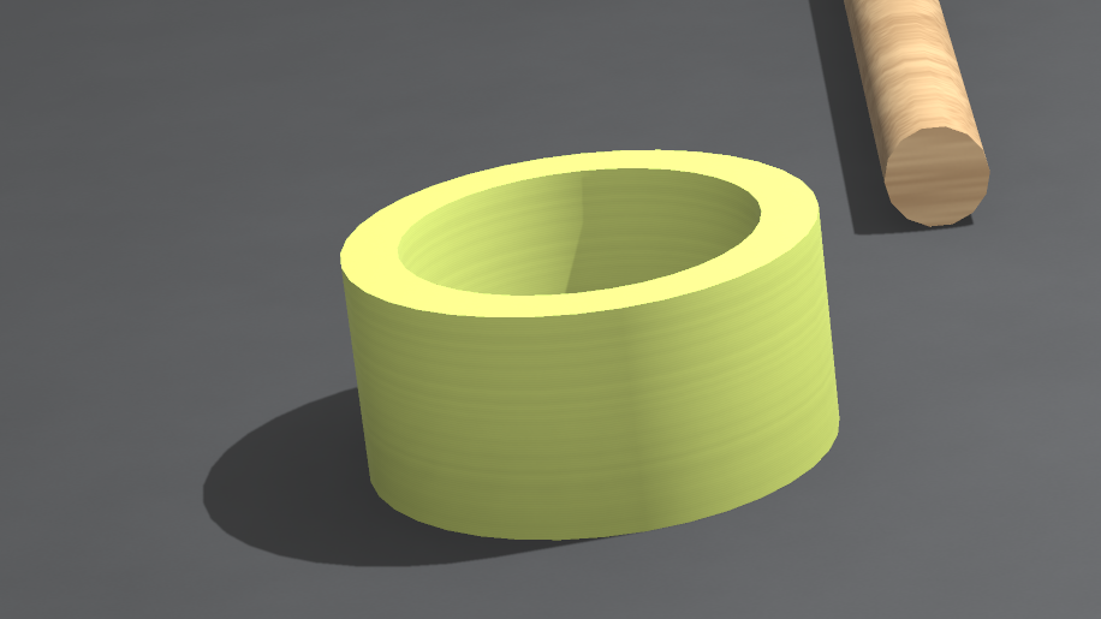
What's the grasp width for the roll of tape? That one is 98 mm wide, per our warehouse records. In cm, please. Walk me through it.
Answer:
True size = 9.8 cm (your figure)
No estimate is needed, so the answer is 9.8 cm.
